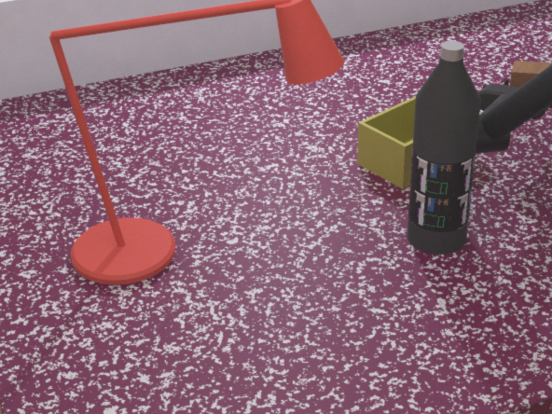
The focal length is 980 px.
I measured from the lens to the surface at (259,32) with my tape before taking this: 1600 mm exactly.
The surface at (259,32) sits 1600 mm from the camera.
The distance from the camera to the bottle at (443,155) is 1073 mm.
